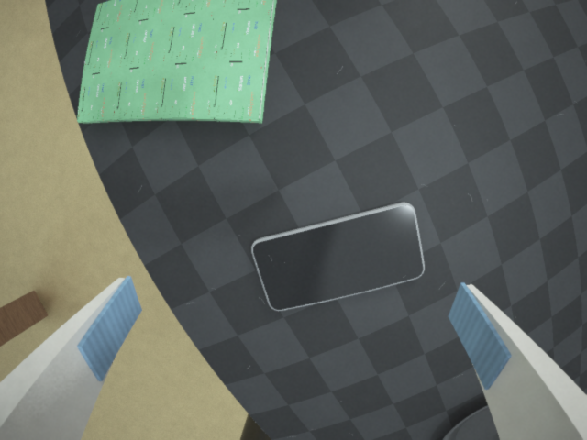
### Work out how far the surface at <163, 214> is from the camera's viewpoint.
27.2 centimeters

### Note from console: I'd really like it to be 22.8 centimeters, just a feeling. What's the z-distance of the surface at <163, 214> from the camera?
27.2 centimeters

